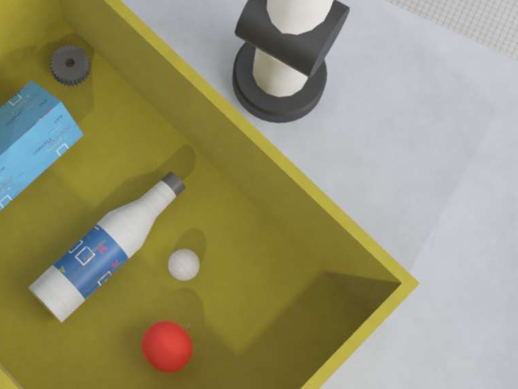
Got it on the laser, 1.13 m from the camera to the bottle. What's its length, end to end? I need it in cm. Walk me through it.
Depth ≈ 113.0 cm (given)
Edges: (44, 305), (178, 178)
Apparent size = sqrt((178 - 44)^2 + (305 - 178)^2) = 185 px
Focal length ≈ 1150 px
True size = depth * apparent size / focal length = 113.0 * 185 / 1150 = 18.2 cm
